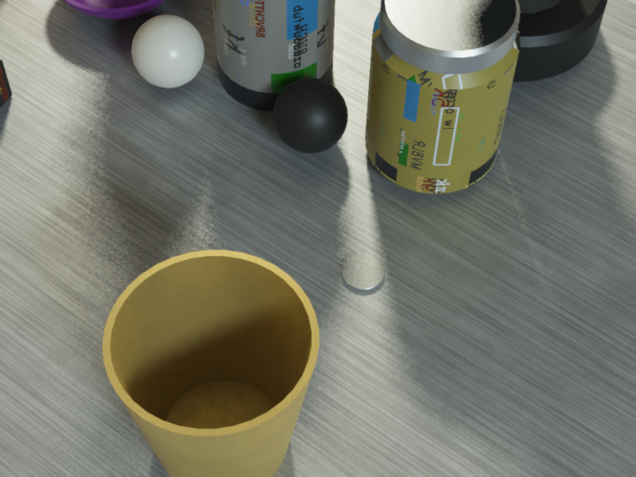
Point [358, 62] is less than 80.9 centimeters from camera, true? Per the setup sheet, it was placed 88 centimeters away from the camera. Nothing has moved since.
no
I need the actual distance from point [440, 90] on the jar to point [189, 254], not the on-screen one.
19.4 centimeters
